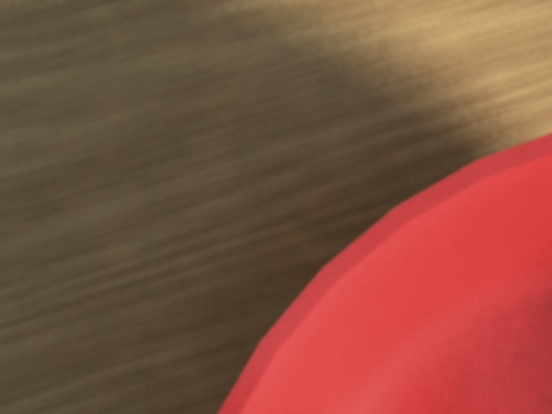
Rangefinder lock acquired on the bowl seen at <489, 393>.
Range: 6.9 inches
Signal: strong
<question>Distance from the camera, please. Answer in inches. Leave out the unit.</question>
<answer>6.9</answer>
